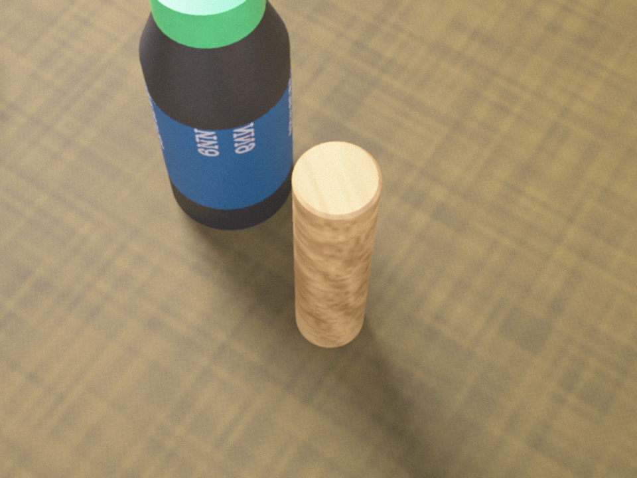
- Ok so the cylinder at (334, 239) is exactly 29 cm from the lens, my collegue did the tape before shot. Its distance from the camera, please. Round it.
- The range from the camera to the cylinder at (334, 239) is 29 cm.
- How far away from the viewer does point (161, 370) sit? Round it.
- The distance from the camera to point (161, 370) is 37 cm.
